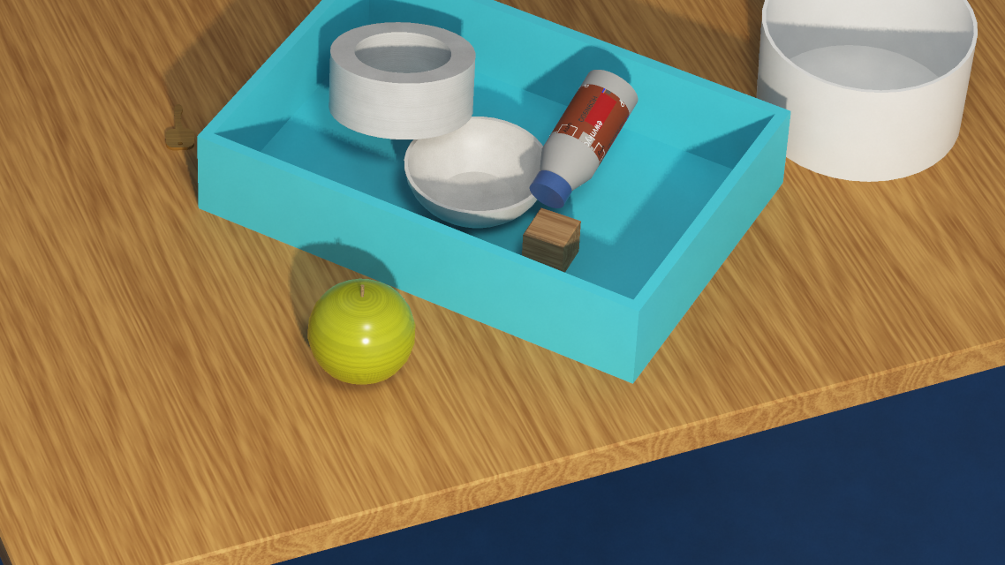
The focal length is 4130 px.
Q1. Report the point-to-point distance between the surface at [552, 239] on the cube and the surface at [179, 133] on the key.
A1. ~1.1 ft.

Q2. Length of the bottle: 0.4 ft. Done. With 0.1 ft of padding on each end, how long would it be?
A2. 0.6 ft.

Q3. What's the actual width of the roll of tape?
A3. ~0.4 ft.

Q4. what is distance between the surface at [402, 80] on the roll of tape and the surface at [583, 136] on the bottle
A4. ~0.5 ft.

